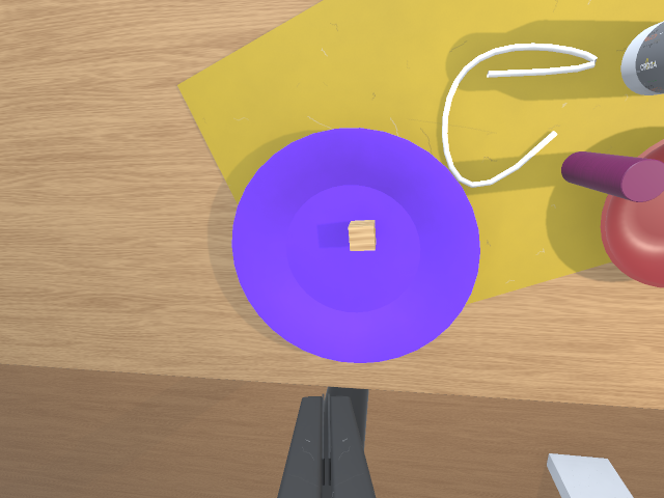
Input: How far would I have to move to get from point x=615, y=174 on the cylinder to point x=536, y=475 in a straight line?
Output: 1.668 m
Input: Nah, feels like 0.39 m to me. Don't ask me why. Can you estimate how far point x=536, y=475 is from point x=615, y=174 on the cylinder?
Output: 1.668 m
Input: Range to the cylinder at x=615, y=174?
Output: 0.198 m
